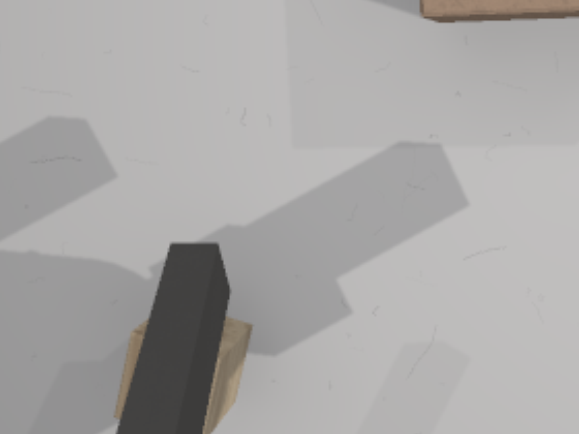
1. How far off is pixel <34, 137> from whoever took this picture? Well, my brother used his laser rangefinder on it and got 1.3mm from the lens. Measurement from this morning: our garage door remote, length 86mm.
1.3mm can't be right. It looks like about 224mm.
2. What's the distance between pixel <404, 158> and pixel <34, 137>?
111mm
